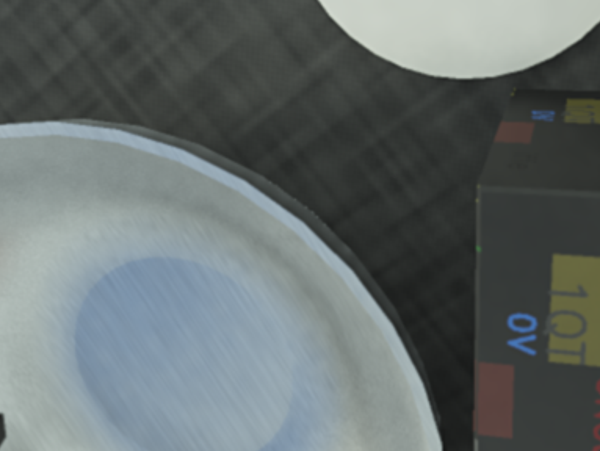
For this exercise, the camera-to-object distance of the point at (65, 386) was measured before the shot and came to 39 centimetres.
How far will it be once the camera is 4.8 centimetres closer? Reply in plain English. Going by the figure you gave, it's 34.2 centimetres.
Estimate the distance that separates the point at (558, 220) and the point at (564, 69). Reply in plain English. It comes to 10.2 centimetres.
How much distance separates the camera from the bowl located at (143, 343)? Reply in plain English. The camera is 37.1 centimetres from the bowl located at (143, 343).
